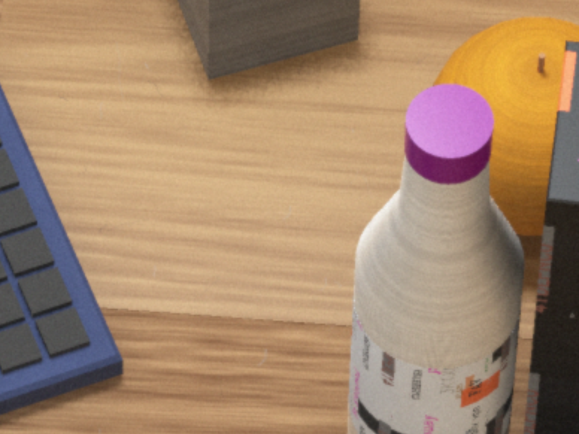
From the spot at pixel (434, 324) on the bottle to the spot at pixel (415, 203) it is 0.06 m.
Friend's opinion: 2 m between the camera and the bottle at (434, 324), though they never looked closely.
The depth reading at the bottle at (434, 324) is 2.08 m.
